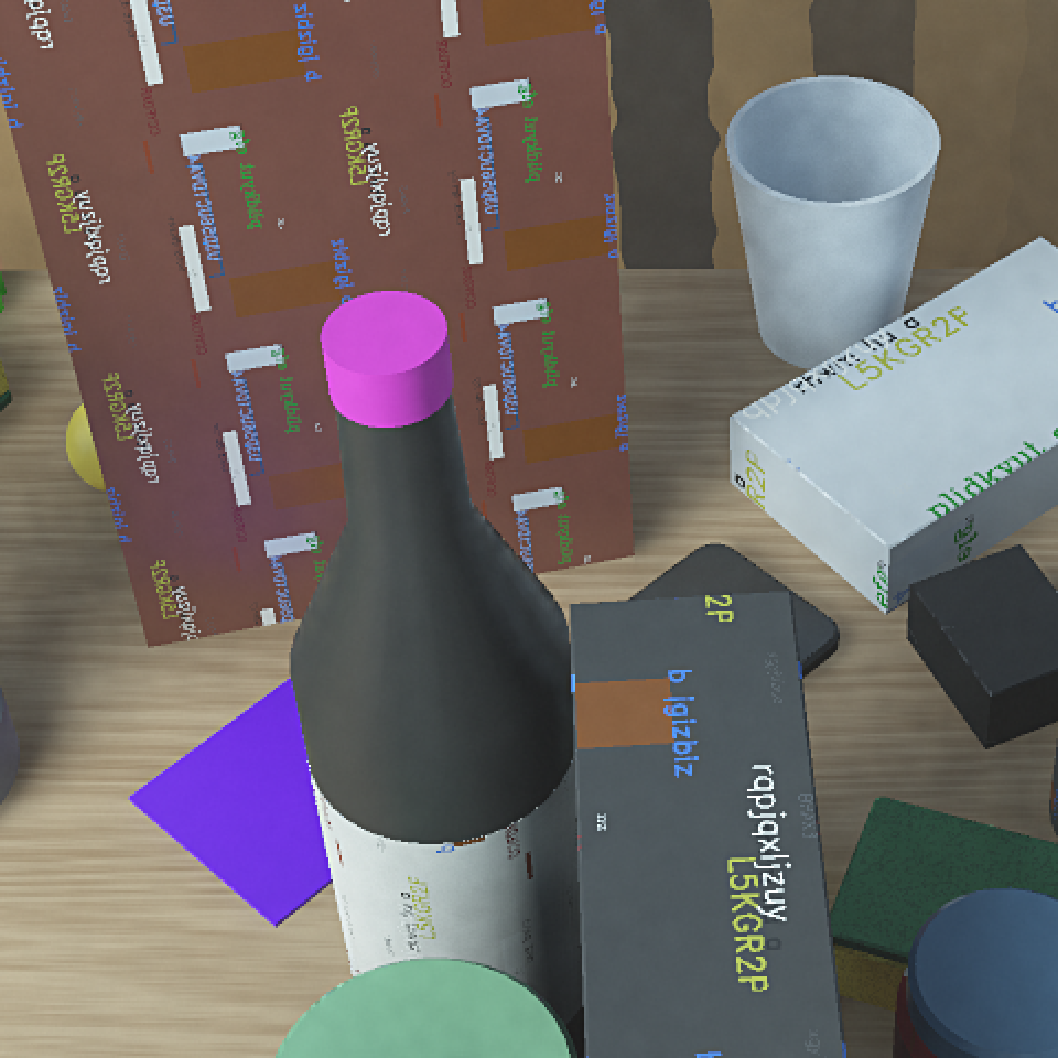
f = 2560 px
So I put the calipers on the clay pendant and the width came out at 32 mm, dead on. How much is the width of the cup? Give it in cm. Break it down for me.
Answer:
Distance ≈ 98.8 cm
Edges: (744, 235), (926, 202)
Size in the image = √((926 − 744)² + (235 − 202)²) = 185 px
Actual size = distance × size in the image / focal length = 98.8 × 185 / 2560 = 7.1 cm
